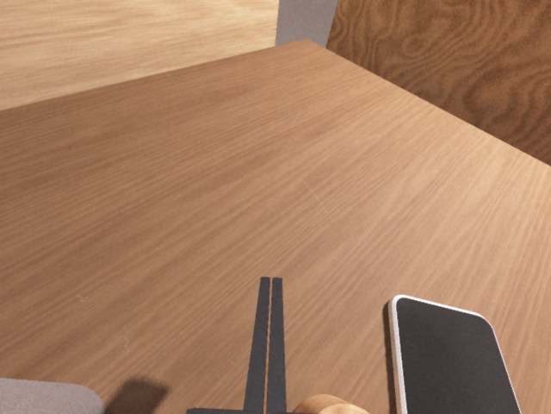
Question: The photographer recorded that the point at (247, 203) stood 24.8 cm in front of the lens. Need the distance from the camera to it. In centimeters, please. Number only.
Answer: 24.8

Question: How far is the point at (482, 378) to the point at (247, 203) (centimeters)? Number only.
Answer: 24.9

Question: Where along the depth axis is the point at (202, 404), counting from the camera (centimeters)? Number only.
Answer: 14.9

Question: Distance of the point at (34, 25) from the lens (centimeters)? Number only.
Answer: 34

